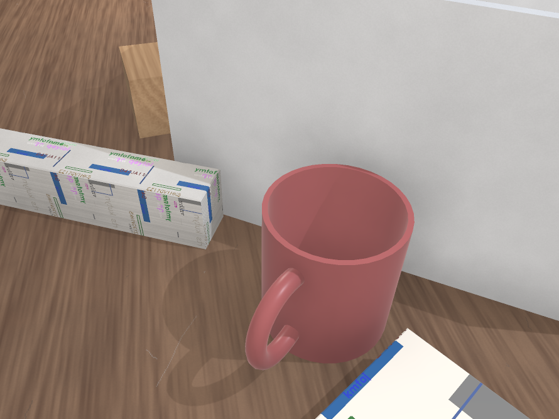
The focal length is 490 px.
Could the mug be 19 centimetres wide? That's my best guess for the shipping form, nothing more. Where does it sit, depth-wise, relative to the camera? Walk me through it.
Real span: about 6.9 cm
Edge pixels: (262, 262), (398, 278)
Span in the image = sqrt((398 - 262)^2 + (278 - 262)^2) = 137 px
Distance = focal length * real span / span in the image = 490 * 6.9 / 137 = 24.7 cm
